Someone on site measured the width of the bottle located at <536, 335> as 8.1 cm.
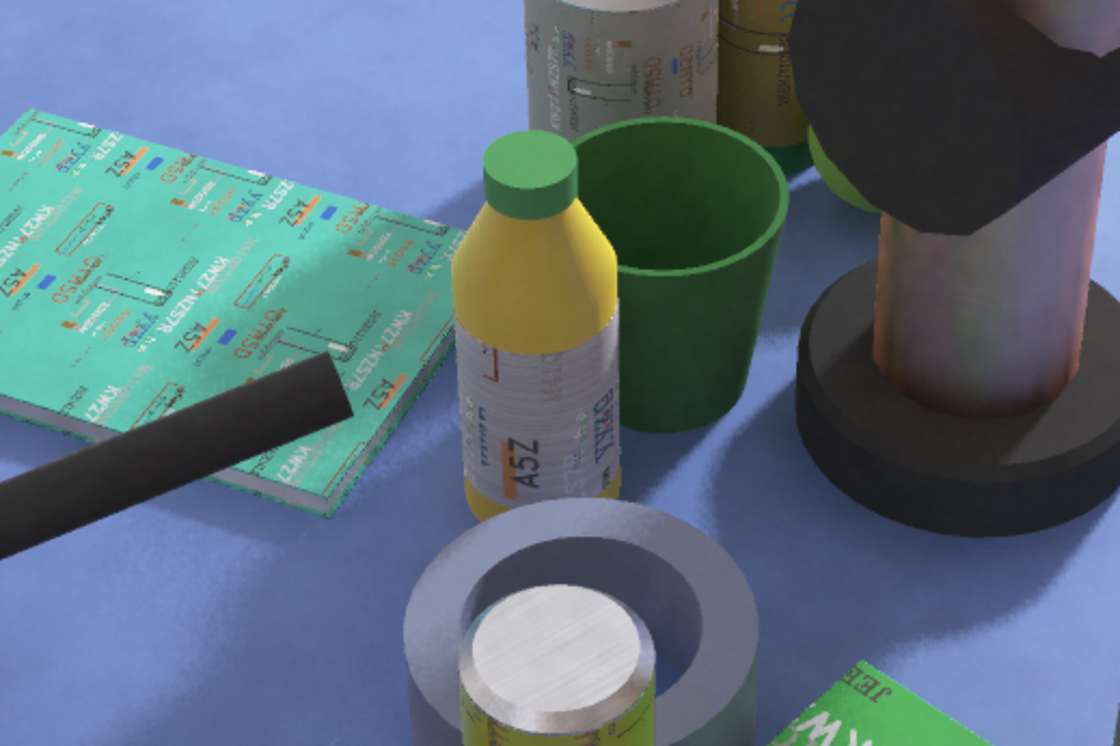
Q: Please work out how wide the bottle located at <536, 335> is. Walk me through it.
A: Physical size = 8.1 cm, as given
There's nothing to calculate: the width is 8.1 cm.
